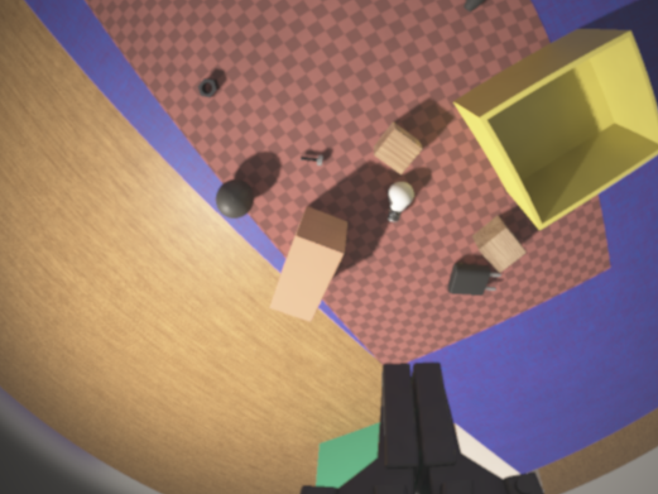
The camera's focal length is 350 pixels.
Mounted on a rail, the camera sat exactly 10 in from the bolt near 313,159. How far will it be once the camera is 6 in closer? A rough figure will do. 4 in
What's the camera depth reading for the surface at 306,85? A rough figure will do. 9 in
